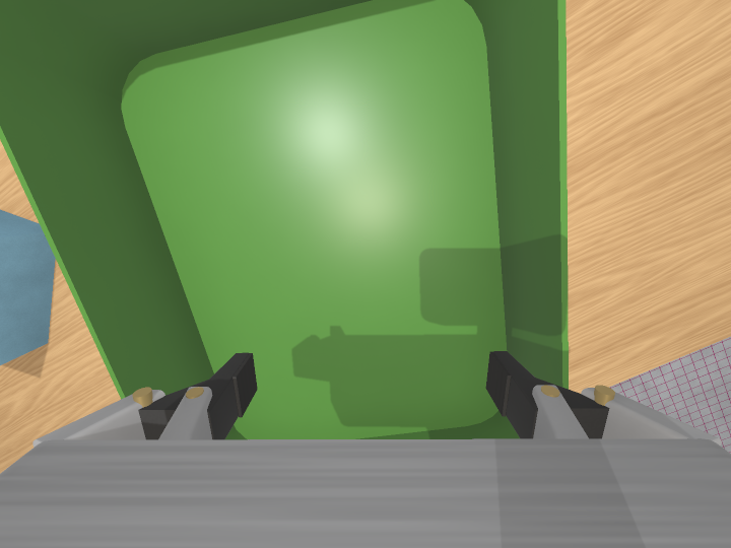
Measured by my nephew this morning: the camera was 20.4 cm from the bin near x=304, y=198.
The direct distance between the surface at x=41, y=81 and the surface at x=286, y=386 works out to 22.8 cm.
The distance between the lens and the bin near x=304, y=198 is 20.4 cm.
